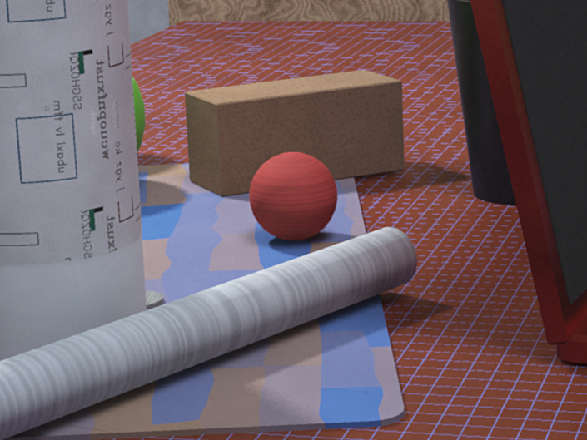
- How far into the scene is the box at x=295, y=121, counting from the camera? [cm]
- Close to 96.3 cm.
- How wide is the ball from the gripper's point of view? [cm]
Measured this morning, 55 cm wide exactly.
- Roughly 3.9 cm. The 55 cm figure must have the wrong number or unit.
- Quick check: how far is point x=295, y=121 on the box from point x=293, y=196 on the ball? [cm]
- 12.5 cm
